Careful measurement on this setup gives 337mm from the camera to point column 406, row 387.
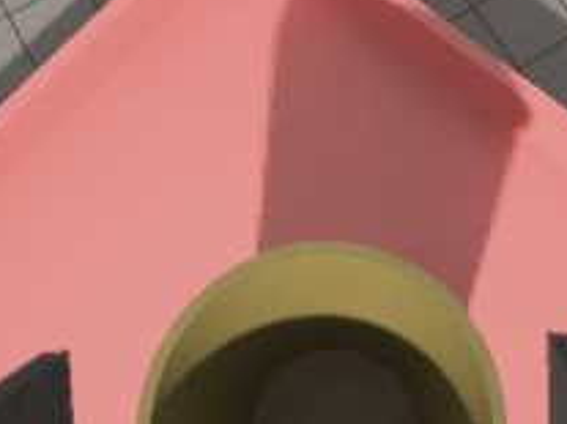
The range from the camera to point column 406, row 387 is 337mm.
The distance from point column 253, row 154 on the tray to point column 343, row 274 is 114mm.
